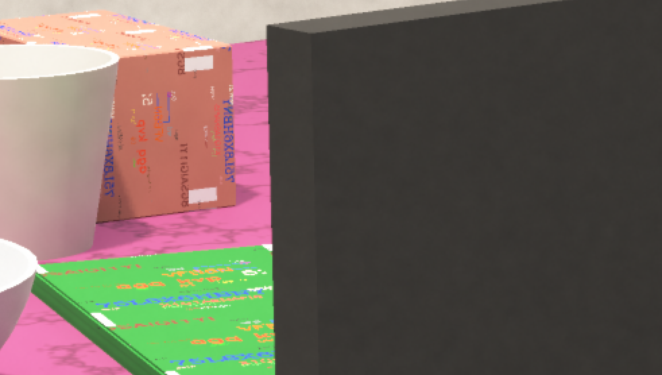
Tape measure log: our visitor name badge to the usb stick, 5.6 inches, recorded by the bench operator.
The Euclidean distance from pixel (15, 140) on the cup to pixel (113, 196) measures 4.2 inches.
